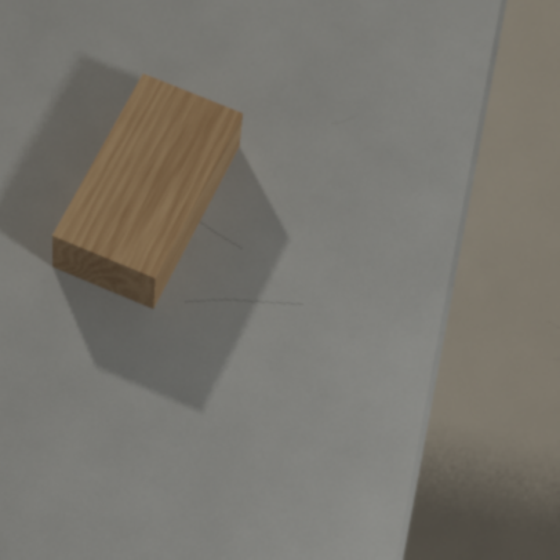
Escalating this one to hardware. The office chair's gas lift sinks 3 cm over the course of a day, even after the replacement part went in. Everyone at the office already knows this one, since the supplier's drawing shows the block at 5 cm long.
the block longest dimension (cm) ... 5
